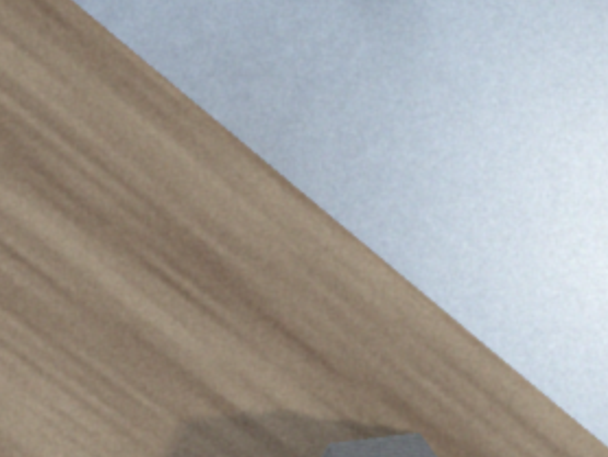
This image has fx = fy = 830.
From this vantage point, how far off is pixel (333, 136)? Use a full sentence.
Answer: Pixel (333, 136) sits 1.009 m from the camera.
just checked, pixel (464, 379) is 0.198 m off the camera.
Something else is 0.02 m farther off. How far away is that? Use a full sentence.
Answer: That would be 0.218 m.
